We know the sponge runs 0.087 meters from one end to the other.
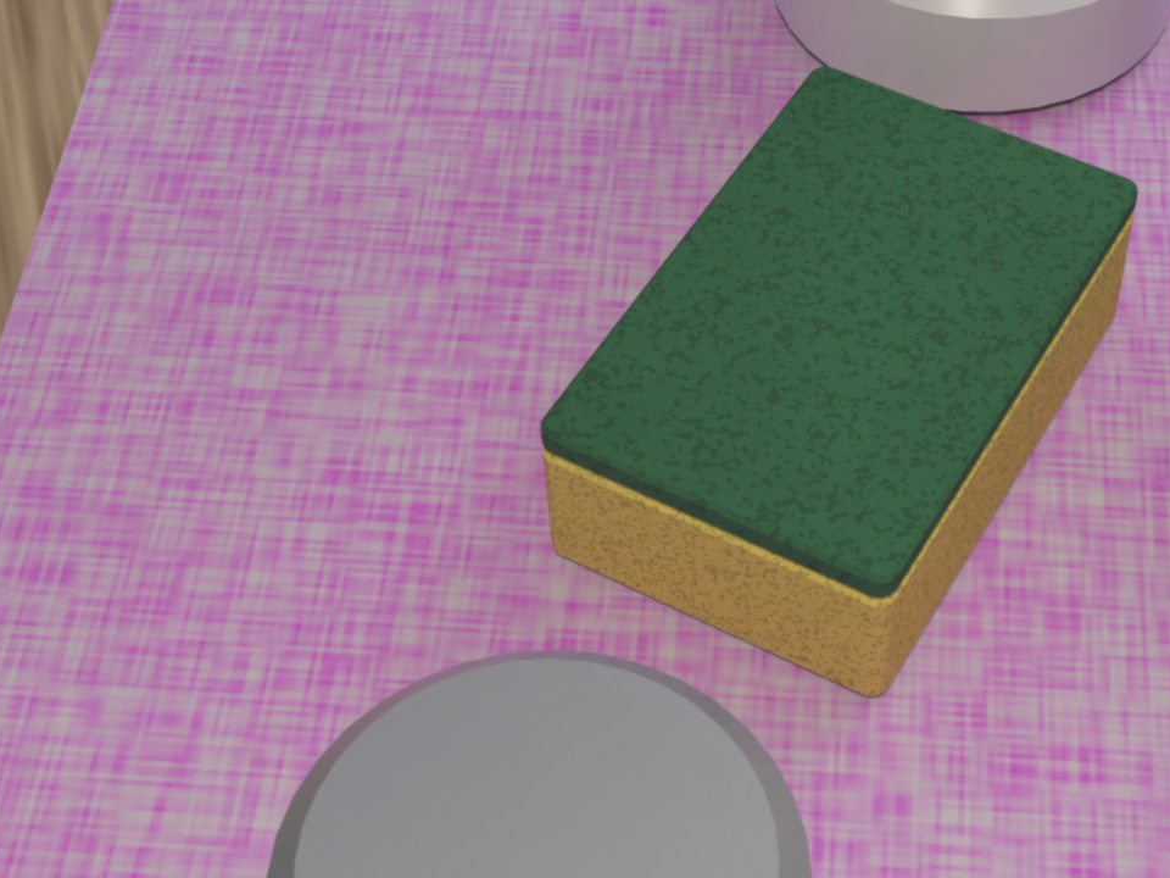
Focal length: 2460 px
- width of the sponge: 0.059 meters
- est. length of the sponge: 0.087 meters
